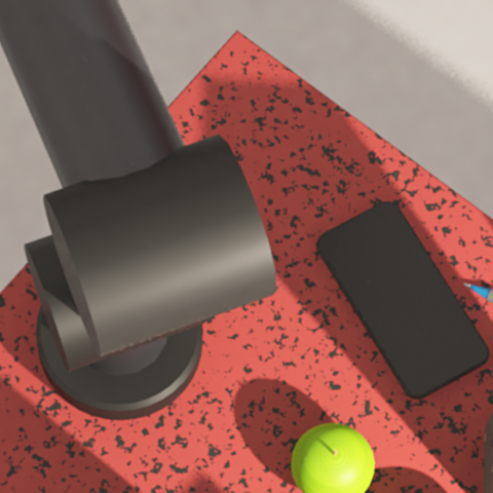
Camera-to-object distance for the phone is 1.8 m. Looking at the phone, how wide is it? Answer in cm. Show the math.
Distance from the camera ≈ 180.0 cm (your figure)
Edges: (362, 324), (442, 275)
Size in pixels = √((442 - 362)² + (324 - 275)²) = 94 px
Focal length ≈ 2270 px
Real size = distance from the camera · size in pixels / focal length = 180.0 · 94 / 2270 = 7.5 cm
